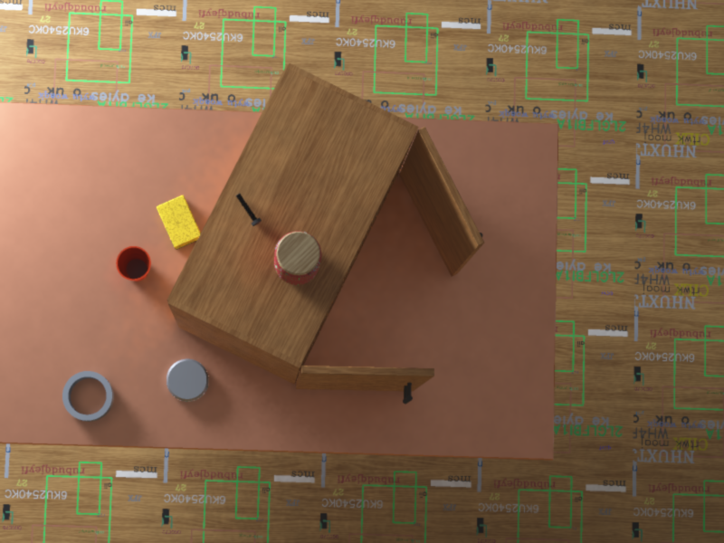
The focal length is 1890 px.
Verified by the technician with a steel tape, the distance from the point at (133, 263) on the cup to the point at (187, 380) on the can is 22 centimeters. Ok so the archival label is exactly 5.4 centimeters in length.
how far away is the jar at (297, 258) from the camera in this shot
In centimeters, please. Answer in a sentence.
The camera is 267 centimeters from the jar at (297, 258).
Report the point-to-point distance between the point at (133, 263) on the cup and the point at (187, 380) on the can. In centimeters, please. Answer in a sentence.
It comes to 22 centimeters.
